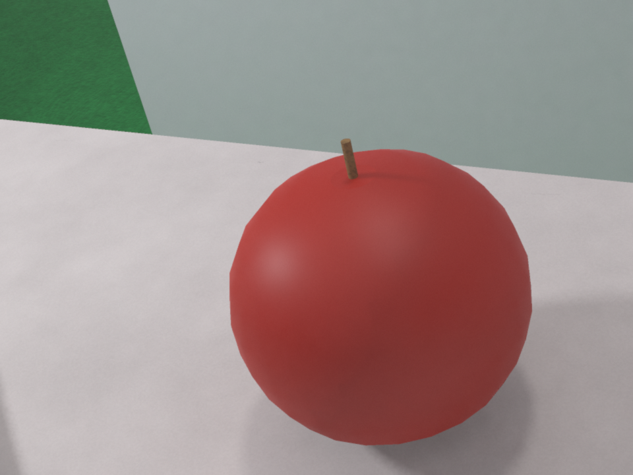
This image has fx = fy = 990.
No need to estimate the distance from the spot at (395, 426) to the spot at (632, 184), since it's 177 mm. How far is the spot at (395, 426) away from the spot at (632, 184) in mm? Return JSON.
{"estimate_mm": 177}

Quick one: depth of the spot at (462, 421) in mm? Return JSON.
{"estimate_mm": 279}

